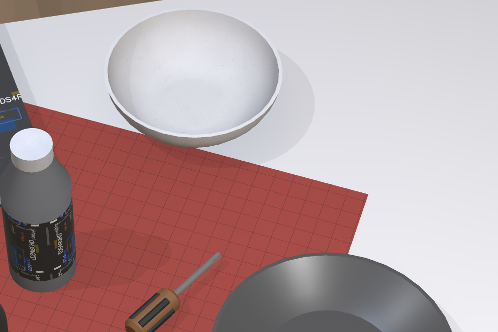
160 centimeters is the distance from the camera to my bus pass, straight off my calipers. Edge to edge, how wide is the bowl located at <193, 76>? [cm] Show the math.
Depth ≈ 127.2 cm
Opposite edges: (104, 77), (282, 77)
Apparent size = 282 − 104 = 178 px
Focal length ≈ 1560 px
True size = depth × apparent size ÷ focal length = 127.2 × 178 ÷ 1560 = 14.5 cm
